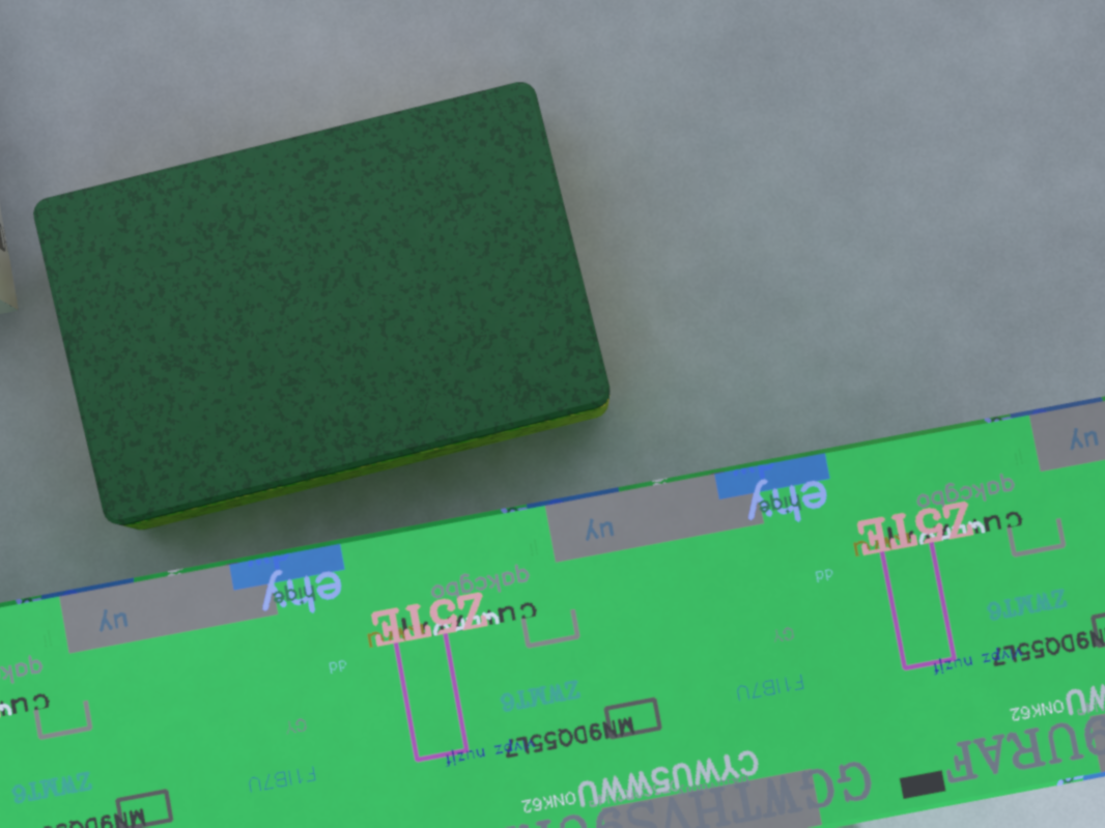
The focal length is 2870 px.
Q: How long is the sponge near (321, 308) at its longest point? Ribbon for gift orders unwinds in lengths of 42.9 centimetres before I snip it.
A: 10.3 centimetres
